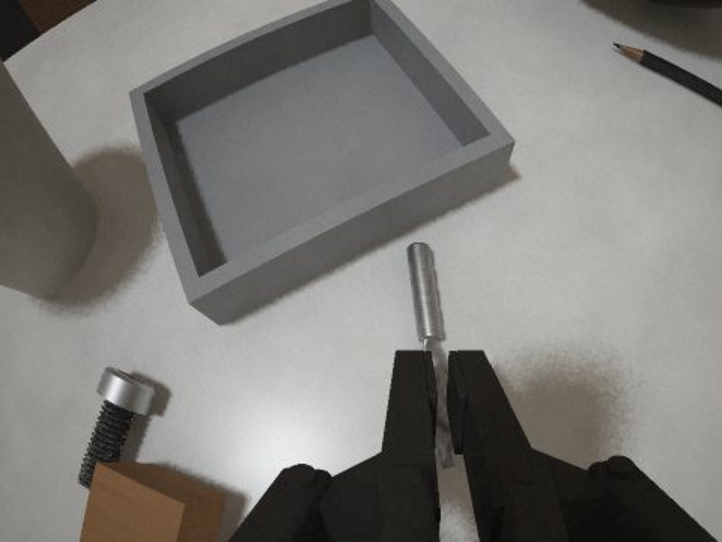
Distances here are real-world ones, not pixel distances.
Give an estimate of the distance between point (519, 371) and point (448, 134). approx 8.9 cm
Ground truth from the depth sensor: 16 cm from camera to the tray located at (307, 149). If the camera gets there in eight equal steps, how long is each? Going by the figure you gave, it's 2 cm.
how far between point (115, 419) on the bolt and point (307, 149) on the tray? I get 10.8 cm.
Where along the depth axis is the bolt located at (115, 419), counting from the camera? 12.2 cm.
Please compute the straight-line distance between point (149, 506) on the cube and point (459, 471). 8.2 cm
